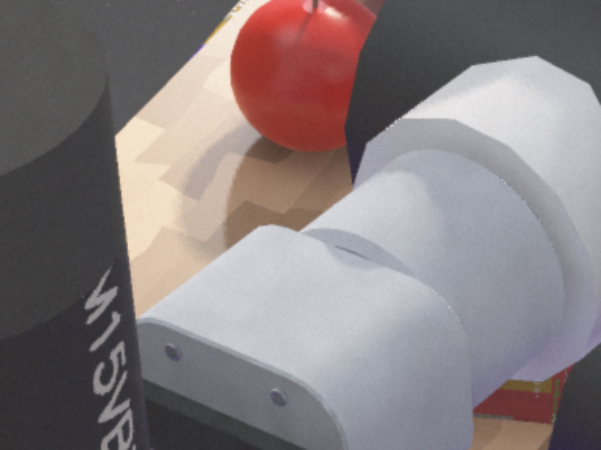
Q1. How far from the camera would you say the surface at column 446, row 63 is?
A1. about 106.6cm

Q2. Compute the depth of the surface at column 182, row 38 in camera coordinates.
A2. about 299.8cm

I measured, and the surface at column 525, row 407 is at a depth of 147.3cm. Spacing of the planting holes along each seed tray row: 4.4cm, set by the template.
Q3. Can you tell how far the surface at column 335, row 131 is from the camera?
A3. about 158.3cm

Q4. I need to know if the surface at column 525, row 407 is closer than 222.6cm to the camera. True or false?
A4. true

